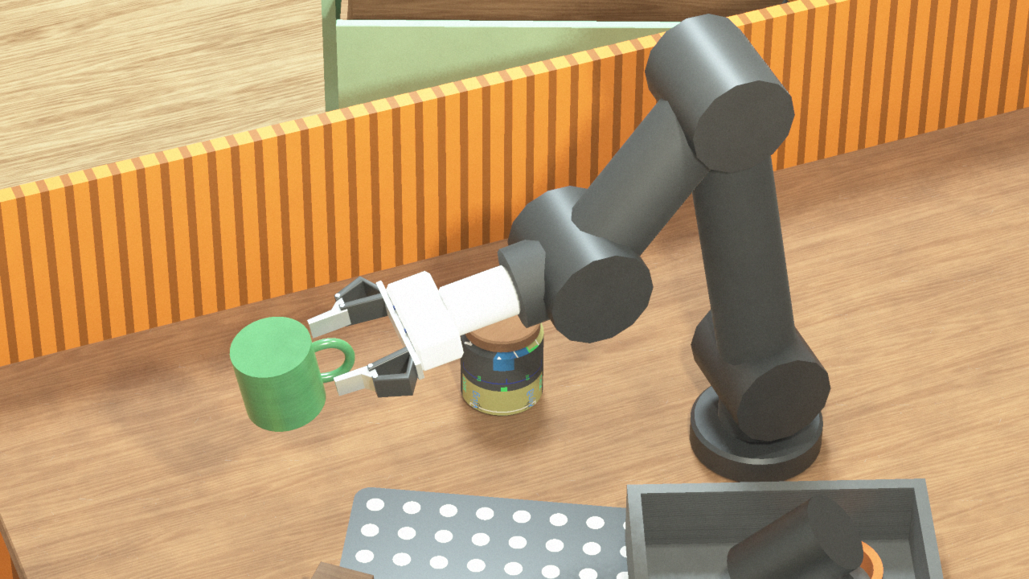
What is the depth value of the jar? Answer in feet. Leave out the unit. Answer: 11.9
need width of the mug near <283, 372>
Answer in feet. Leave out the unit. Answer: 0.3
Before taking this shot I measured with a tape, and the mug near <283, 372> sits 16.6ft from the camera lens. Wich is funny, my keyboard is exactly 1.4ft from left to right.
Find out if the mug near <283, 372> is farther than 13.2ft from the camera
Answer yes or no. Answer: yes
